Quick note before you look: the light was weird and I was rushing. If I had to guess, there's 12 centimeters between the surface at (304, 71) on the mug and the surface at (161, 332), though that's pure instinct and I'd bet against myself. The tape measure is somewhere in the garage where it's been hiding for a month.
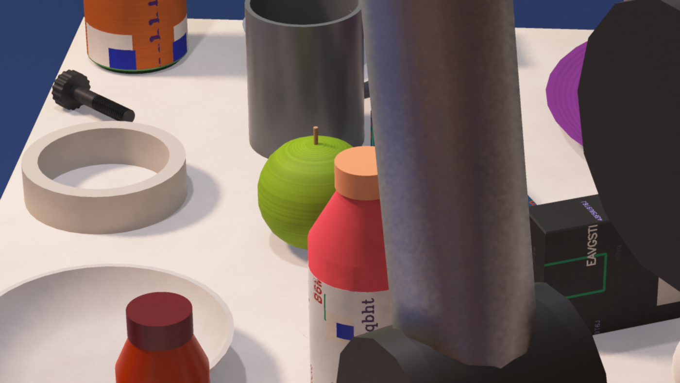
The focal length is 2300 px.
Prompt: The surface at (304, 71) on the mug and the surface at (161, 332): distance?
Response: roughly 34.5 centimeters

